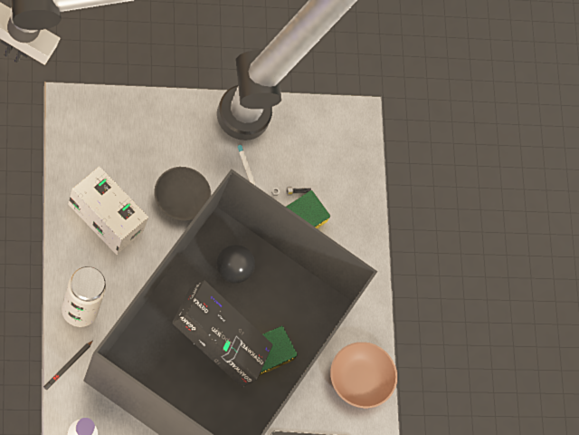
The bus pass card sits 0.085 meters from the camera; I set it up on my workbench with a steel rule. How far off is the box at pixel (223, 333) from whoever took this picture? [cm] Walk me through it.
True span ≈ 9.3 cm
Opposite edges: (205, 353), (241, 314)
Span in pixels = √((241 − 205)² + (353 − 314)²) = 53 px
Focal length ≈ 2010 px
Distance from the camera = focal length × true span / span in pixels = 2010 × 9.3 / 53 = 352.7 cm
